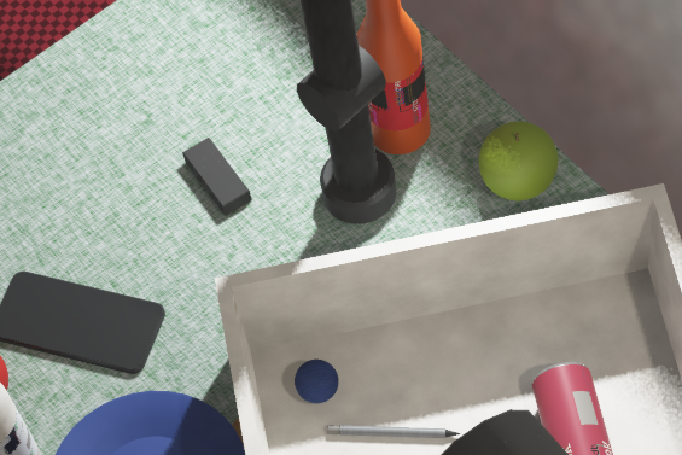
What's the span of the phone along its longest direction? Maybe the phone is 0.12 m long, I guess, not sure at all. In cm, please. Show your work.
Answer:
Depth ≈ 182.2 cm
Edges: (0, 303), (154, 340)
Size in pixels = sqrt((154 - 0)^2 + (340 - 303)^2) = 158 px
Focal length ≈ 1940 px
Real size = depth * size in pixels / focal length = 182.2 * 158 / 1940 = 14.8 cm
